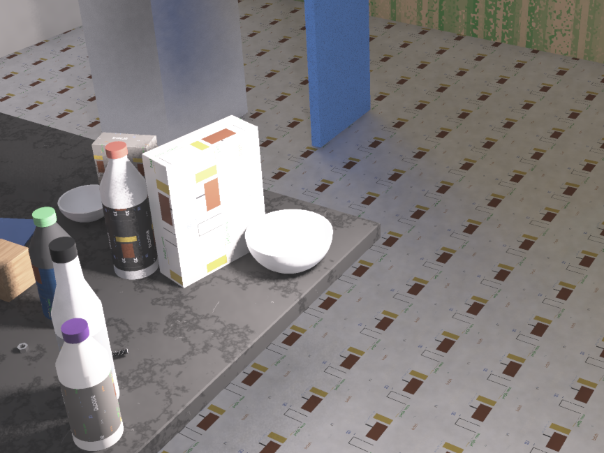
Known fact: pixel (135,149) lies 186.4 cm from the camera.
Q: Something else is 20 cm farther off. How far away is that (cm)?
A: 206.4 cm
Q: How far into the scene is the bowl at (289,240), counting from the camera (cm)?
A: 194.4 cm
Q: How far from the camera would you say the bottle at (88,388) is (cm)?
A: 141.3 cm
